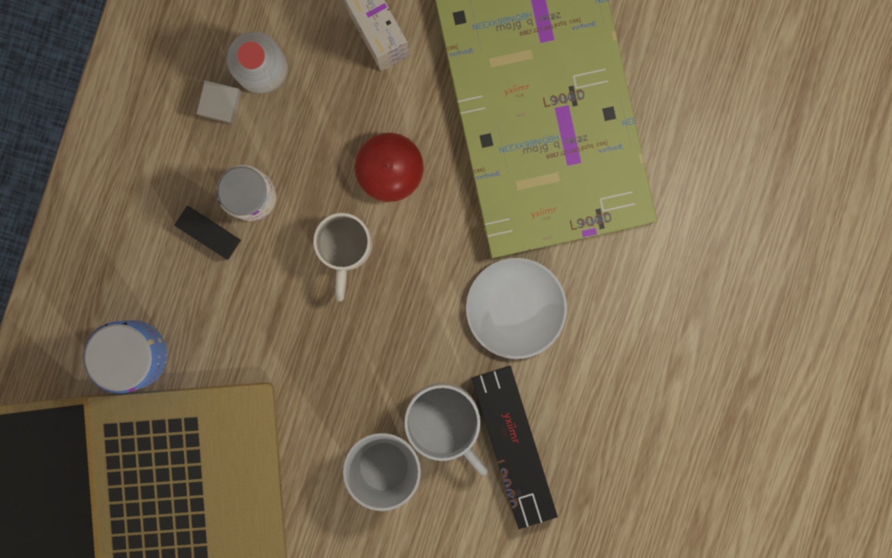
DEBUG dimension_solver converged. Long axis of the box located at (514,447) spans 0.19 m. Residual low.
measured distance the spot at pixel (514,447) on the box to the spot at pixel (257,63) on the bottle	0.55 m
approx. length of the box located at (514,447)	0.19 m
